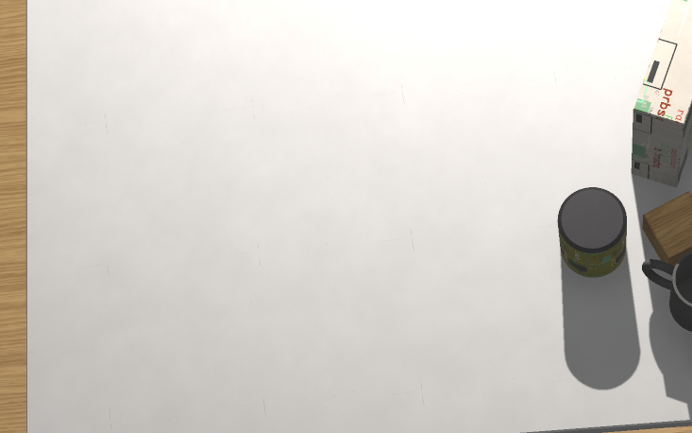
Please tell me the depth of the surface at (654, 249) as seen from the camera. 6.7 ft
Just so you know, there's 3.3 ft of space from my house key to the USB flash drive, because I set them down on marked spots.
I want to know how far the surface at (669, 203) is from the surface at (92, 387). 2.2 ft
